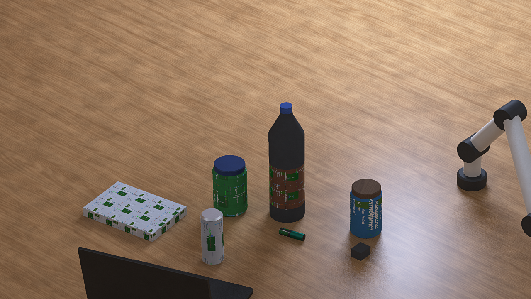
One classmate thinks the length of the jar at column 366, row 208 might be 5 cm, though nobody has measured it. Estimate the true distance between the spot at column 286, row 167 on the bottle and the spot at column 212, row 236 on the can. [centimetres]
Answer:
The 3D distance between the spot at column 286, row 167 on the bottle and the spot at column 212, row 236 on the can comes to 27 cm.
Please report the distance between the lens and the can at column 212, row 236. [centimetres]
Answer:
Relative to the camera, the can at column 212, row 236 sits at a depth of 483 cm.
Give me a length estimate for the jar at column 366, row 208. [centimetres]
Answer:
The overall length of the jar at column 366, row 208 works out to 15 cm.
